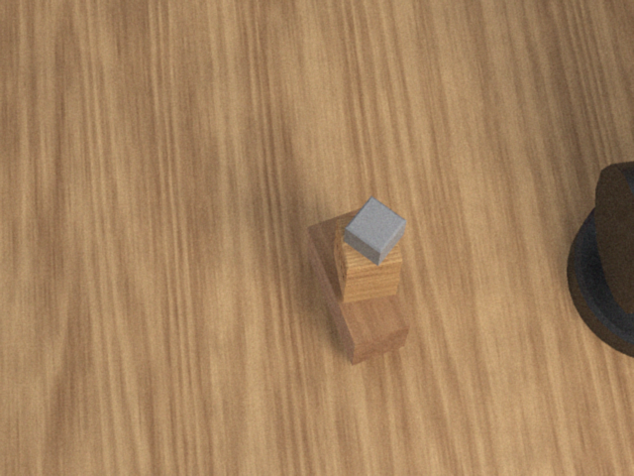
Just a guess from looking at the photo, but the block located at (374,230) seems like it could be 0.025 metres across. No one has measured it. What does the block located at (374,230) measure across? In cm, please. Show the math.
Depth ≈ 73.0 cm
Endpoints: (354, 216), (394, 245)
Size in the image = sqrt((394 - 354)^2 + (245 - 216)^2) = 49 px
Focal length ≈ 1160 px
Physical size = depth * size in the image / focal length = 73.0 * 49 / 1160 = 3.1 cm
